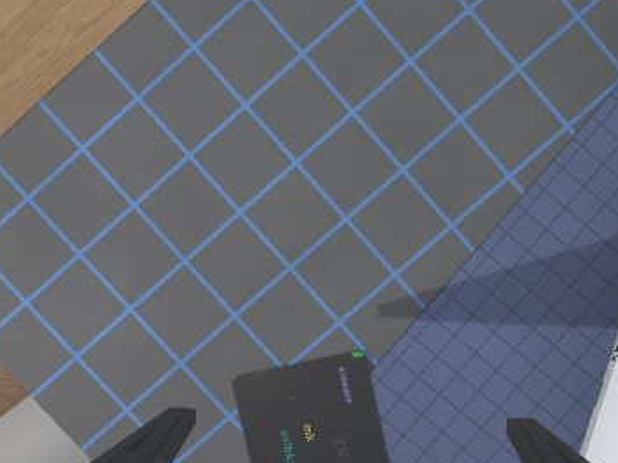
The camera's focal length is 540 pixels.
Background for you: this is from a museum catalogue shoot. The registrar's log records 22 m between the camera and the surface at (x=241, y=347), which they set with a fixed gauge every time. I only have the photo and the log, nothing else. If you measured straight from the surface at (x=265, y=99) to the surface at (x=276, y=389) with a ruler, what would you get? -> About 11.4 centimetres.
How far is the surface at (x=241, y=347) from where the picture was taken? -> Roughly 22.1 centimetres. The 22 m figure must have the wrong number or unit.
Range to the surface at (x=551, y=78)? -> About 19.4 centimetres.
